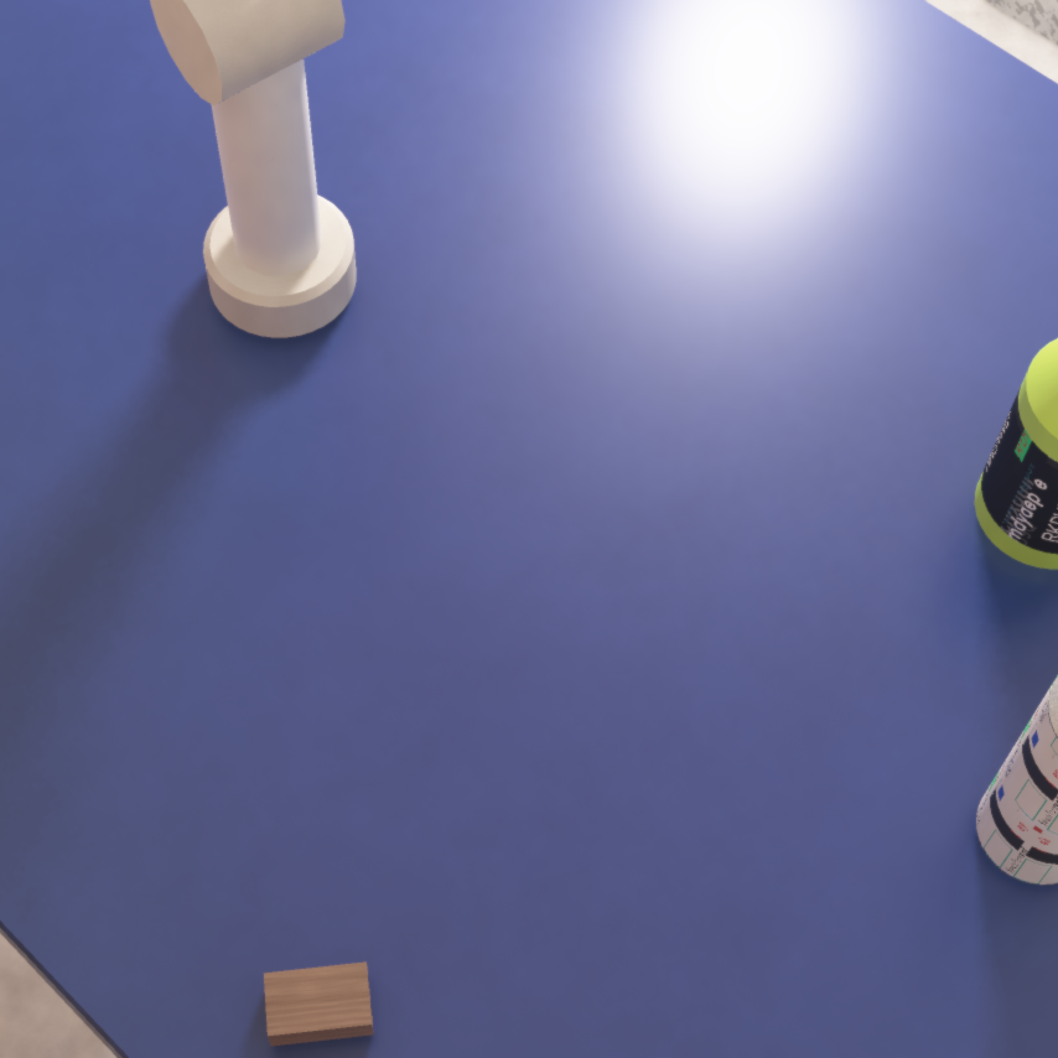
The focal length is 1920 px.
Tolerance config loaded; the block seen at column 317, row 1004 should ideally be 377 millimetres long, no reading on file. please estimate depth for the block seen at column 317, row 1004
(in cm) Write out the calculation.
Physical size ≈ 4.5 cm
Opposite edges: (266, 1009), (369, 998)
Size in pixels = √((369 - 266)² + (1009 - 998)²) = 104 px
Depth = focal length · physical size / size in pixels = 1920 · 4.5 / 104 = 83.1 cm
